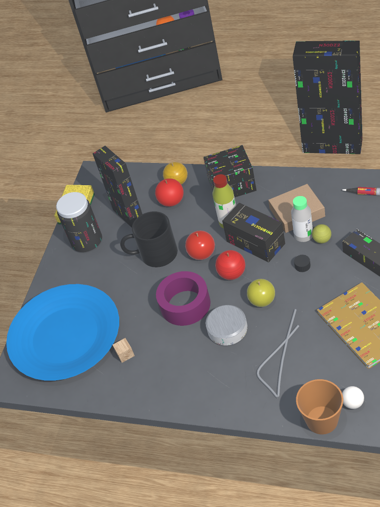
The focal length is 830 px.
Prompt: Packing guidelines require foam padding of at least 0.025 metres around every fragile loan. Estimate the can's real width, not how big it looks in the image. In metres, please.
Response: Around 0.08 metres, I'd say.

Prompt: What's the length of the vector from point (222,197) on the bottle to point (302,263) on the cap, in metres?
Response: Estimated: 0.23 metres.

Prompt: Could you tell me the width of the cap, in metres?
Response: It's about 0.03 metres across.

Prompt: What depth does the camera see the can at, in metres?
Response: I'd estimate 1.72 metres.

